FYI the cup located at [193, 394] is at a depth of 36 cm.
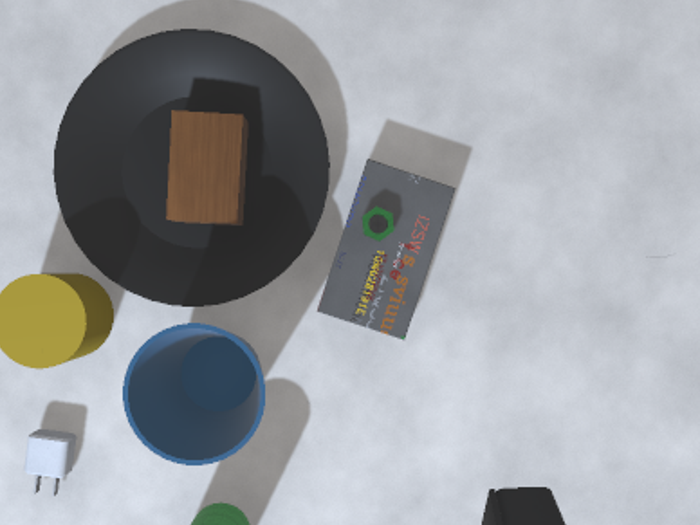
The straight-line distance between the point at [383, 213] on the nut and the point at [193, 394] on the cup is 13 cm.
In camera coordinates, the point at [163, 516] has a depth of 36 cm.
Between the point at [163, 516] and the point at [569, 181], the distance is 27 cm.
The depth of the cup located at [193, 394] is 36 cm.
